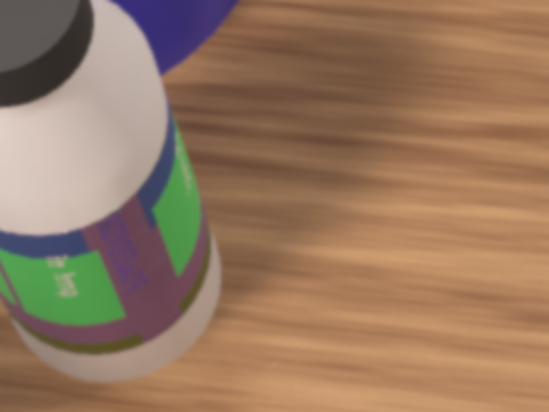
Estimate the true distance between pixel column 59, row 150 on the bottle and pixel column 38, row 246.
Around 30 millimeters.
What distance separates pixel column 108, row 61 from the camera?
The camera is 523 millimeters from pixel column 108, row 61.
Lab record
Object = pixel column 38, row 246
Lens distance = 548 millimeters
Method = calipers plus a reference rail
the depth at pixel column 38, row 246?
It's 548 millimeters.
